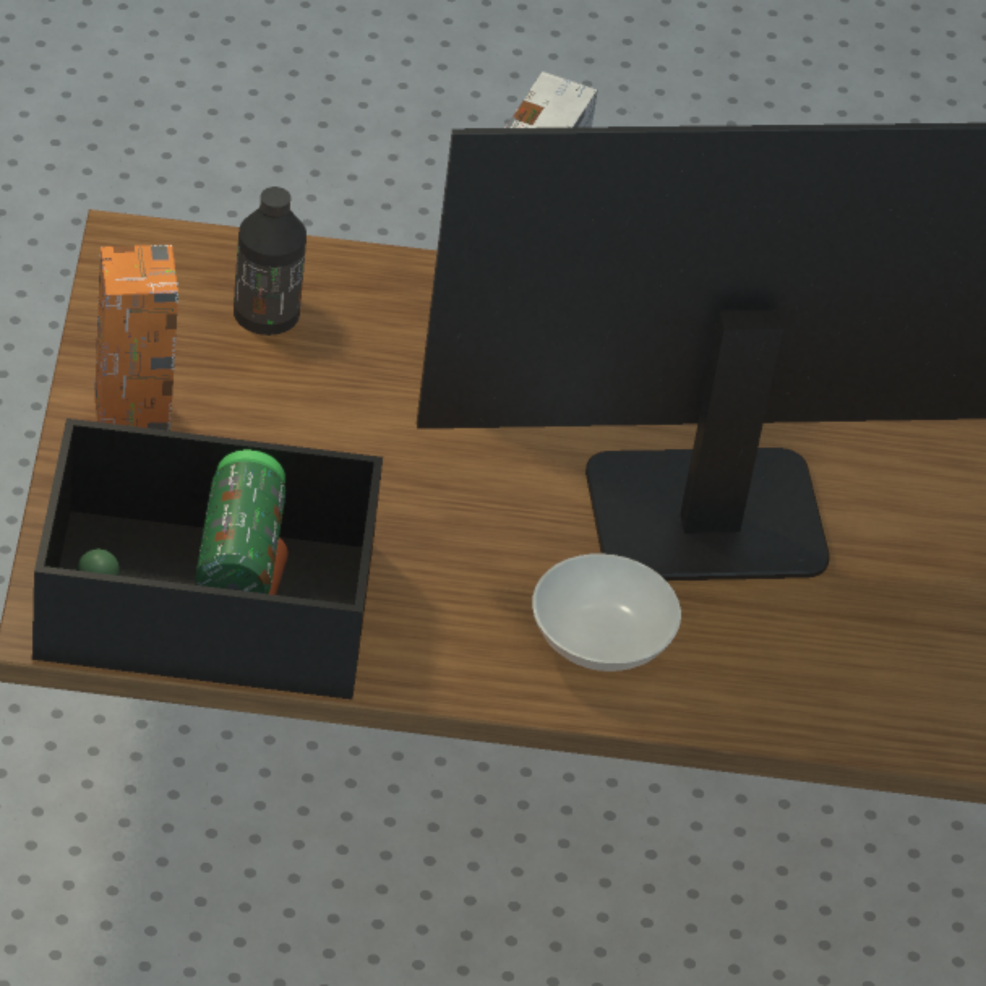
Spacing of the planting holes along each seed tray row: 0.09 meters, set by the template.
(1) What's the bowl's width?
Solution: For the bowl, the width is 0.14 meters.
